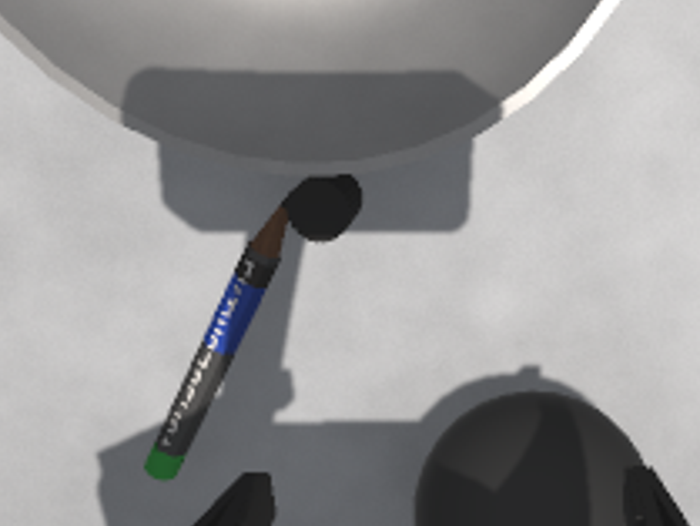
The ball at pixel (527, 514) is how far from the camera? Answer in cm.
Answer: 18.1 centimetres.
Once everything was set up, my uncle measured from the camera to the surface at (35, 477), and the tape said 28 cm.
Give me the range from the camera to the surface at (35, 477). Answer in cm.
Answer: 28 centimetres.
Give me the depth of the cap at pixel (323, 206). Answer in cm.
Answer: 21.5 centimetres.
